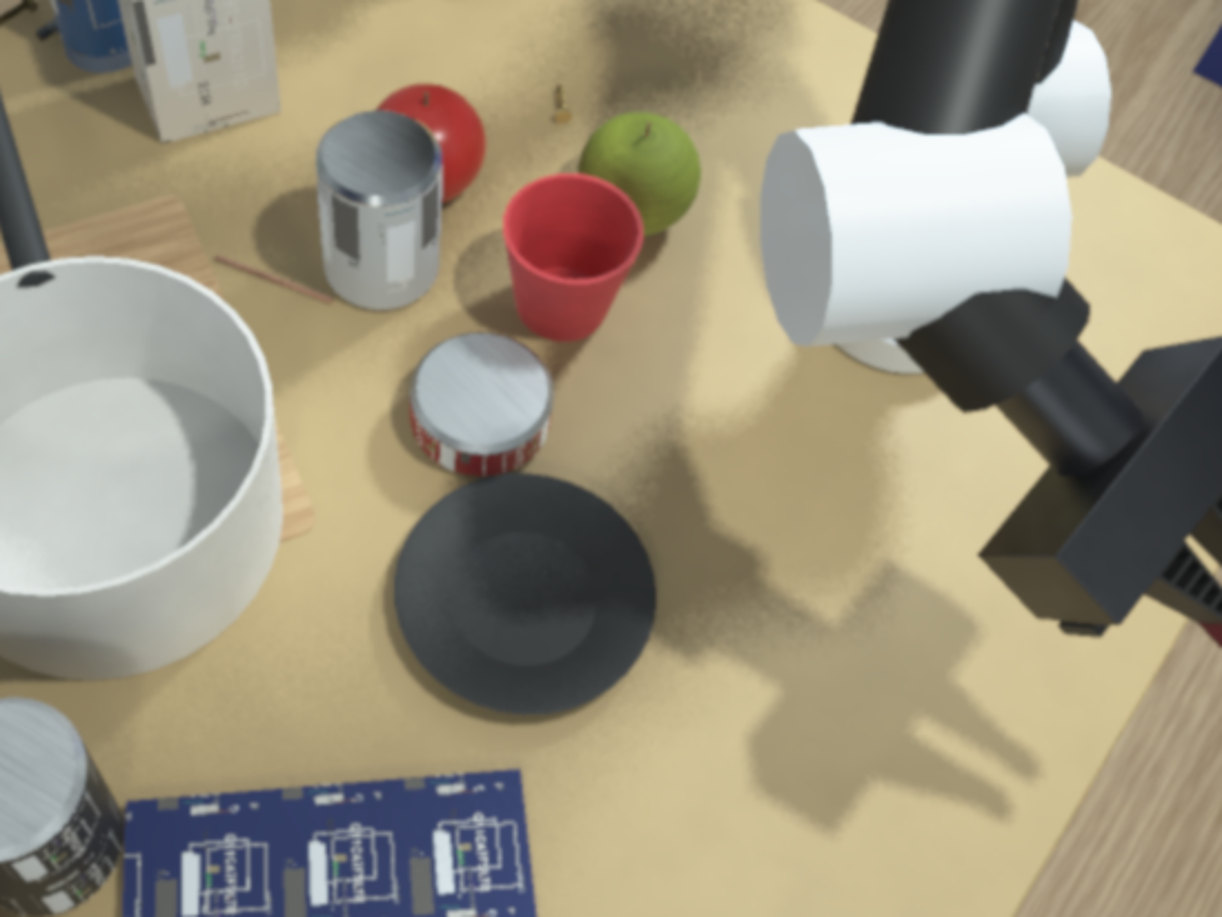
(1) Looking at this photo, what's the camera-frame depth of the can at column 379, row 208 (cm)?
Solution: 83.3 centimeters.
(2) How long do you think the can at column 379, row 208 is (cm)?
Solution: 12.2 centimeters.
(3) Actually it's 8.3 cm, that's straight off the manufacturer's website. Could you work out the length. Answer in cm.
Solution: 8.3 centimeters.
